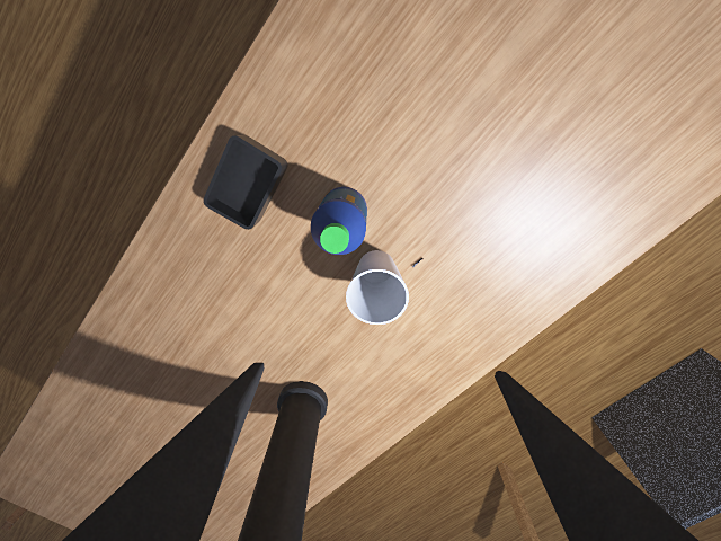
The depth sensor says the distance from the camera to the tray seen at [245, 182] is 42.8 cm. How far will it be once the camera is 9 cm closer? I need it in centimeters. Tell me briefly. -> That comes to 33.8 cm.
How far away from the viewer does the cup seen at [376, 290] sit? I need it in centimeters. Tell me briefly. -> That's 46.1 cm.
